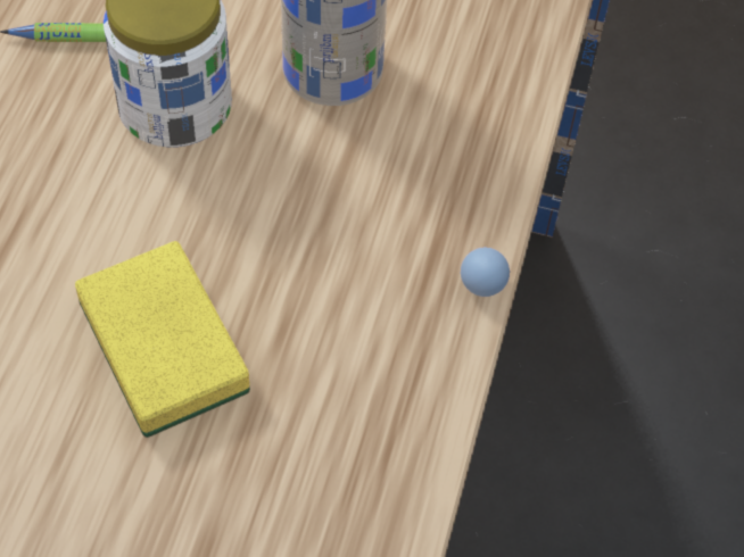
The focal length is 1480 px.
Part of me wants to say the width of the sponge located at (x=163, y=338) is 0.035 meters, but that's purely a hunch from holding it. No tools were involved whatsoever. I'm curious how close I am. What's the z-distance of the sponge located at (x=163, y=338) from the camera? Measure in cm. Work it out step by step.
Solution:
Real size ≈ 7.6 cm
Endpoints: (108, 363), (215, 311)
Size in the image = √((215 - 108)² + (363 - 311)²) = 119 px
Distance from the camera = focal length · real size / size in the image = 1480 · 7.6 / 119 = 94.5 cm
